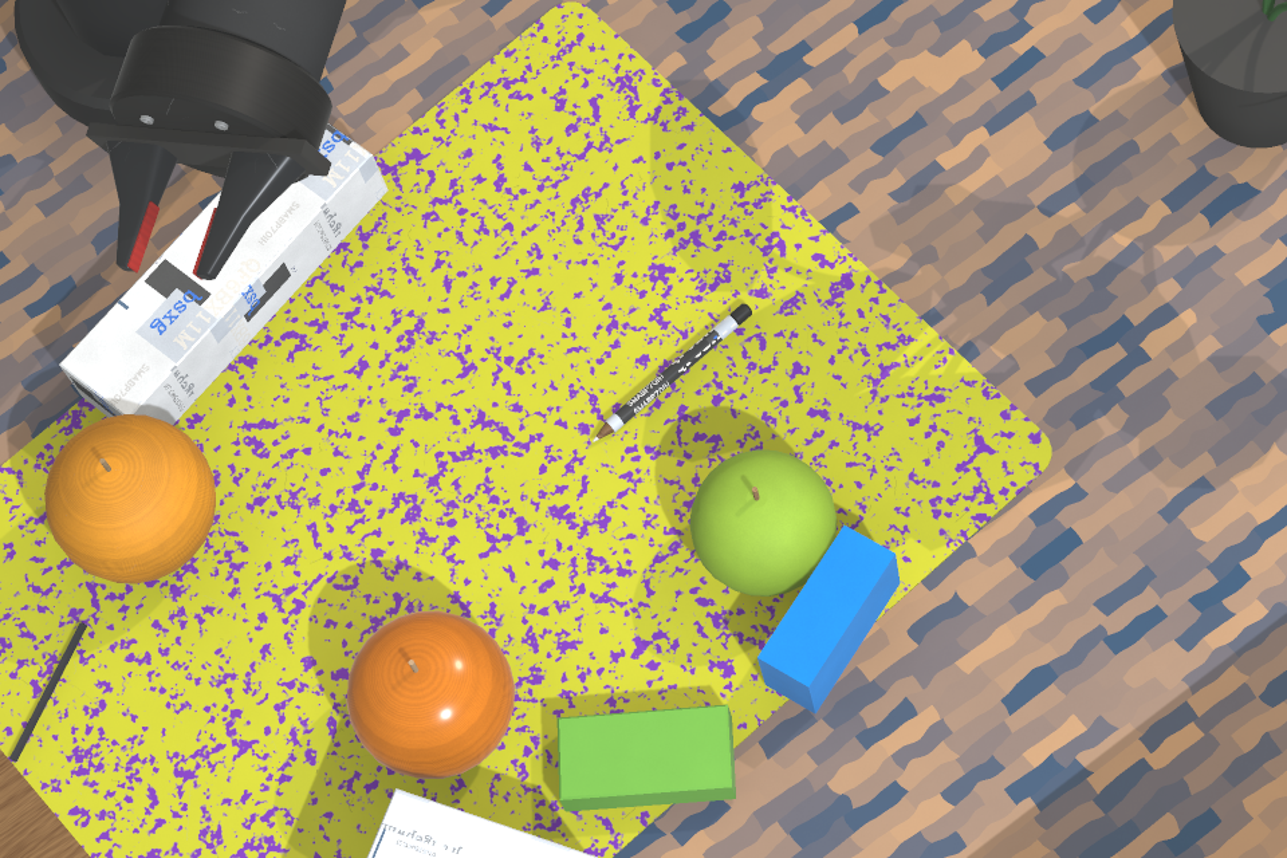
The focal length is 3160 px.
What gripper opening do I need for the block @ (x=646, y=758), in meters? 0.04 m.
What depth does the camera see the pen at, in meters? 1.49 m.
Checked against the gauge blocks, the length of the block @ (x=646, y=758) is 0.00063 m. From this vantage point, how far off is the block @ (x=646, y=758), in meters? 1.4 m.
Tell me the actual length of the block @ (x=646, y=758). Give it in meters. That 0.00063 m doesn't fit this picture. I'd estimate 0.08 m.
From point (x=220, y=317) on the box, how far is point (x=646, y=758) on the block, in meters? 0.3 m.
